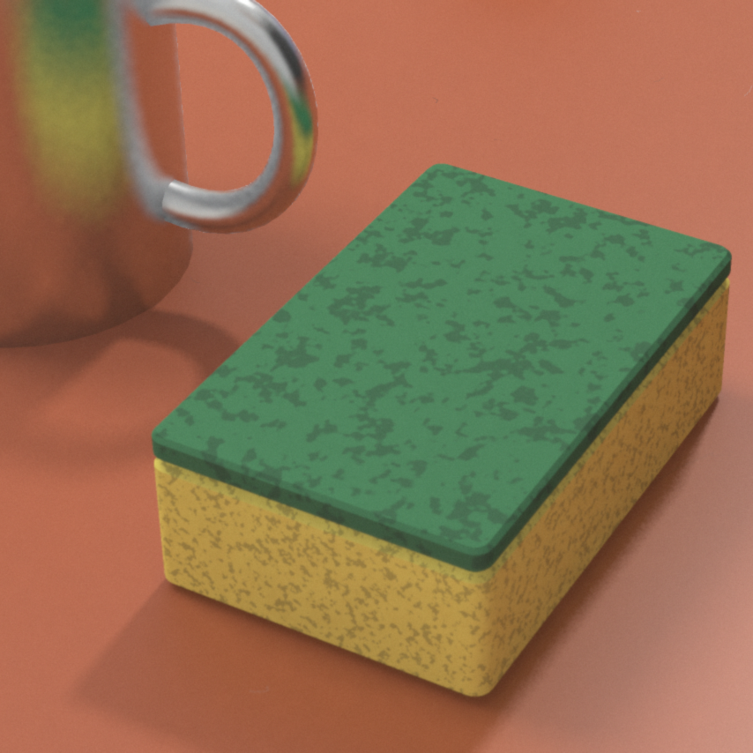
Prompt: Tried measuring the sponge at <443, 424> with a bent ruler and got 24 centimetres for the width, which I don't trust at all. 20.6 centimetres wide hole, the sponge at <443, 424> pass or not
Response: Yes.

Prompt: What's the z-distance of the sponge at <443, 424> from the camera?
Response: 48.7 centimetres.

